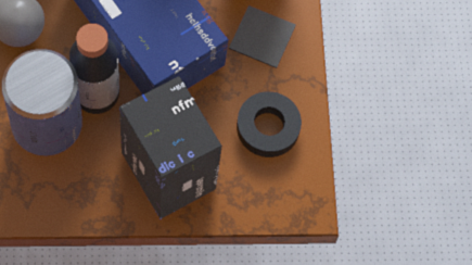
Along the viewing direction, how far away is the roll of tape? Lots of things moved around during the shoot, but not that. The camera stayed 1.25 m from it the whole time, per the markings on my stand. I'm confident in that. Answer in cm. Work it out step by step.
Distance from the camera = 125.0 cm (given)
There's nothing to calculate: the depth is 125.0 cm.
